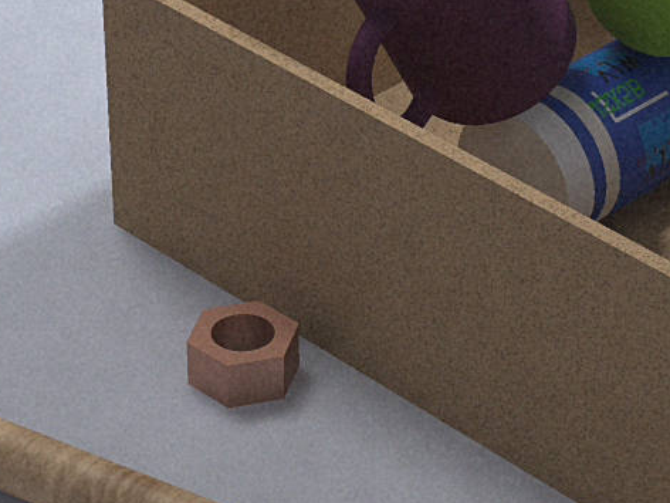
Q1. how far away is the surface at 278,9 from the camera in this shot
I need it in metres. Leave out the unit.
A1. 1.347

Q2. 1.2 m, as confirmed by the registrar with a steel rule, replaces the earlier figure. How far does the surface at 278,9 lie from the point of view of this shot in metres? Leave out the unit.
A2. 1.2

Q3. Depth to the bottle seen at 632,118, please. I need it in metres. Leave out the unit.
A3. 1.162

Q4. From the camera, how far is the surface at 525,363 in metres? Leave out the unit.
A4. 1.046

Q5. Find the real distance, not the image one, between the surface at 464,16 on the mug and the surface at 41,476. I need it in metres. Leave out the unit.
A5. 0.212

